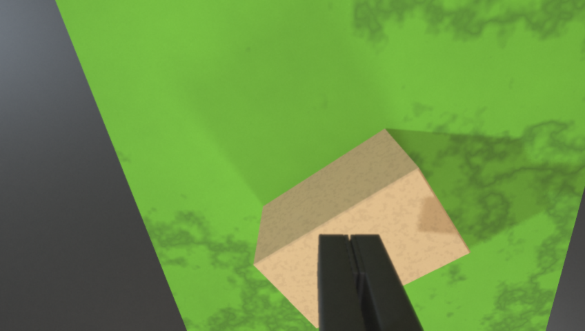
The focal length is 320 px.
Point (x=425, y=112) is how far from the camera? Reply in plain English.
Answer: It's 0.187 metres away.
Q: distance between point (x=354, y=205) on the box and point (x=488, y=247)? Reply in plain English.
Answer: Close to 0.144 metres.
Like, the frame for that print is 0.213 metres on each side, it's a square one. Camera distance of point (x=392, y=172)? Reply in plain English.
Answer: Close to 0.148 metres.
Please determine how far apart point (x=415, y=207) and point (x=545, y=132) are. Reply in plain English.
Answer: Just about 0.114 metres.
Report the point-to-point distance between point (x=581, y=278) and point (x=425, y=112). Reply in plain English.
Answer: Approximately 0.191 metres.
